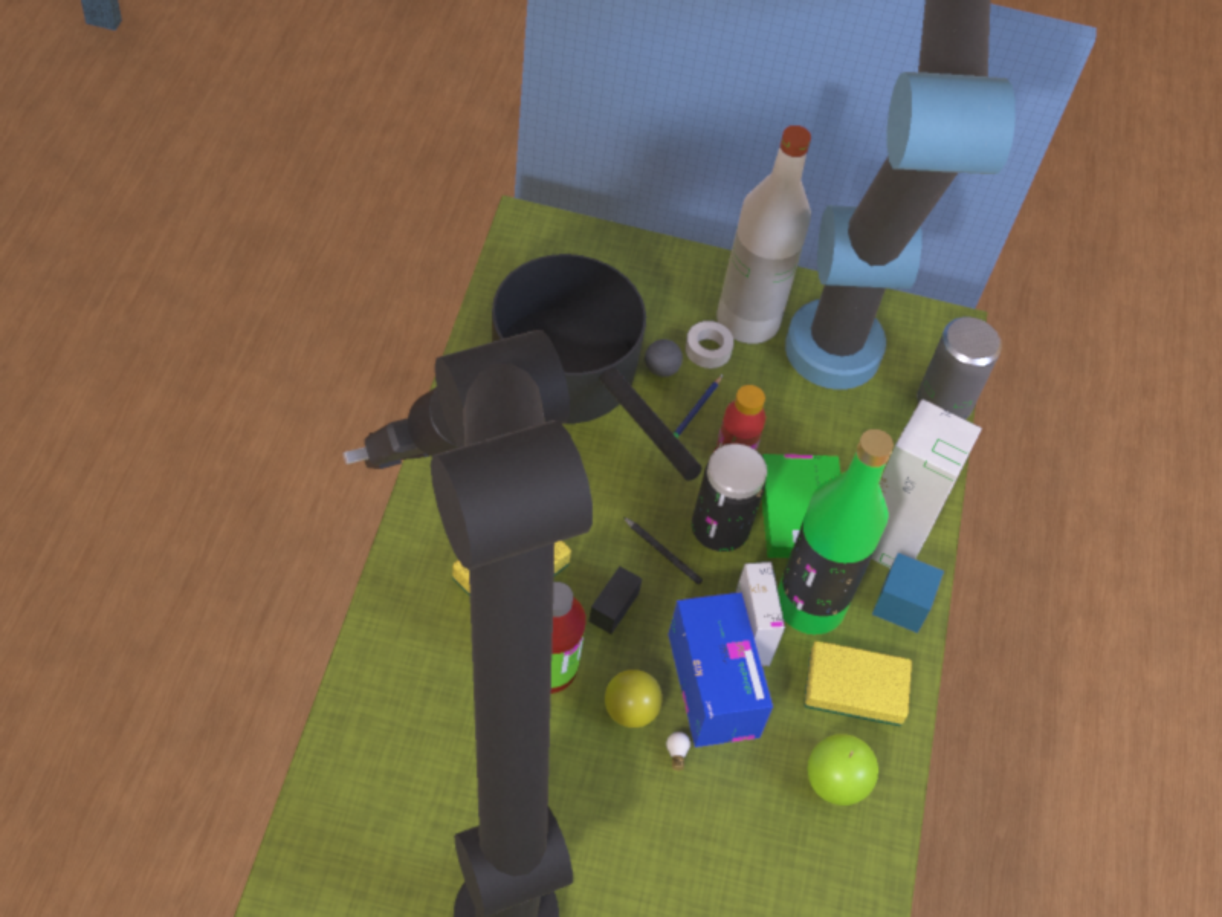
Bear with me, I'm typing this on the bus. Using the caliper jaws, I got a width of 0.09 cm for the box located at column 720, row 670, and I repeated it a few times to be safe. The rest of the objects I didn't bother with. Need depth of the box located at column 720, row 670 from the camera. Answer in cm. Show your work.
0.09 cm can't be right, so I'll go by the picture.
Real span ≈ 8.6 cm
Edges: (678, 678), (760, 659)
Span in pixels = sqrt((760 - 678)^2 + (678 - 659)^2) = 84 px
Focal length ≈ 1620 px
Distance = focal length * real span / span in pixels = 1620 * 8.6 / 84 = 165.9 cm
